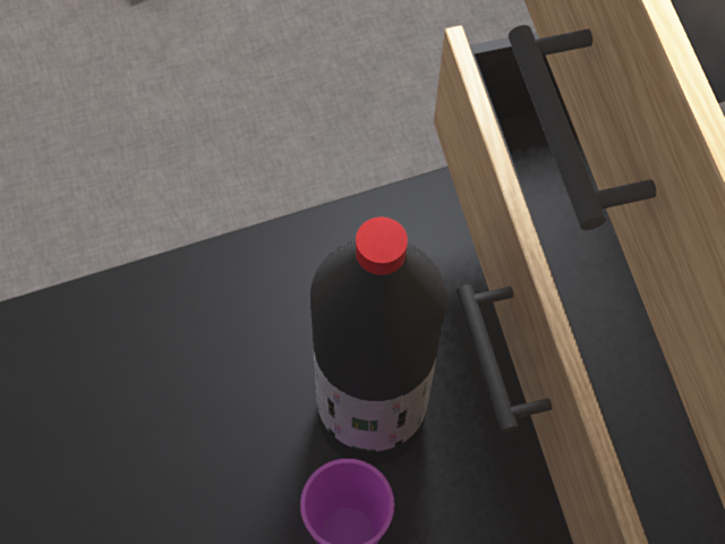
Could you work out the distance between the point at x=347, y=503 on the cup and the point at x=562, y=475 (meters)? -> roughly 0.222m
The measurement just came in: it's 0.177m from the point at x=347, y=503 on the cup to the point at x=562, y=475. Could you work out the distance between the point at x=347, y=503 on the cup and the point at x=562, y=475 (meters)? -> No need to estimate: it's 0.177m.
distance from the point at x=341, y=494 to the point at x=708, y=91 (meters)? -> It comes to 0.422m.
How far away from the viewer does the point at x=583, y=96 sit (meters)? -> 0.432m.
